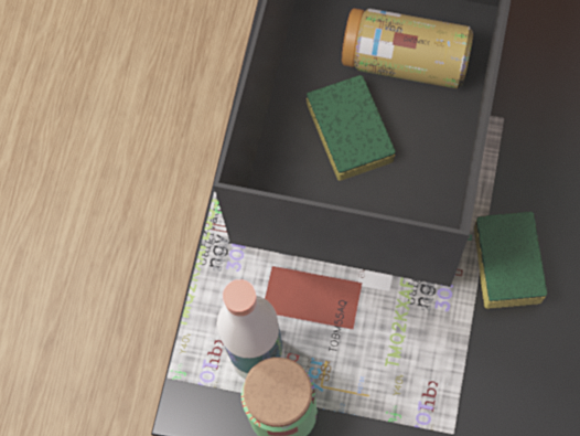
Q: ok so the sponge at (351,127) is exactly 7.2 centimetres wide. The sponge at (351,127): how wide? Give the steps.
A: Real span ~ 7.2 cm (given)
No estimate is needed, so the answer is 7.2 cm.
